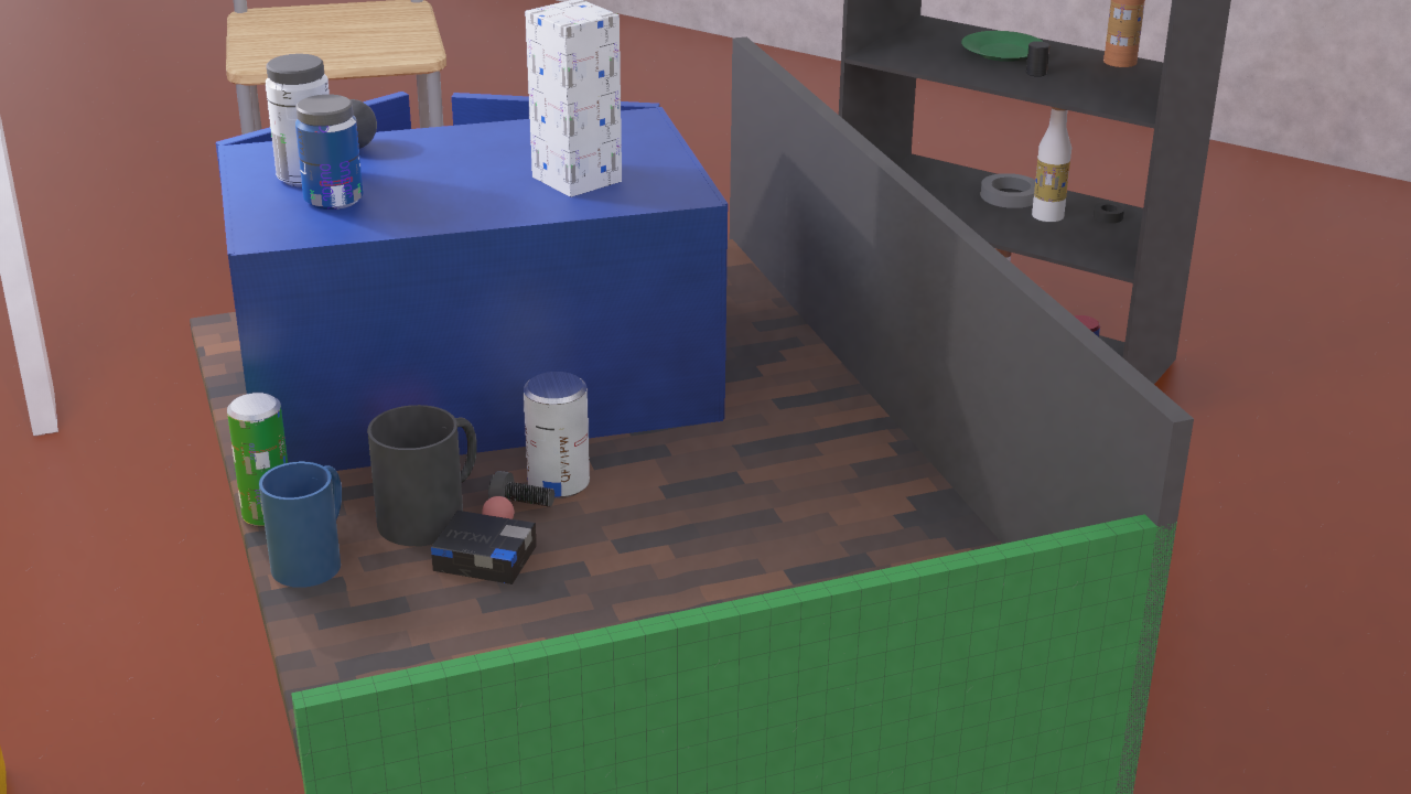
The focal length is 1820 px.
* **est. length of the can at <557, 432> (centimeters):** 13
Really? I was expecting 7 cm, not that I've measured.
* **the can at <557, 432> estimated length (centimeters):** 13
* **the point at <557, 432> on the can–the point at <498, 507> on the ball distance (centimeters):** 10
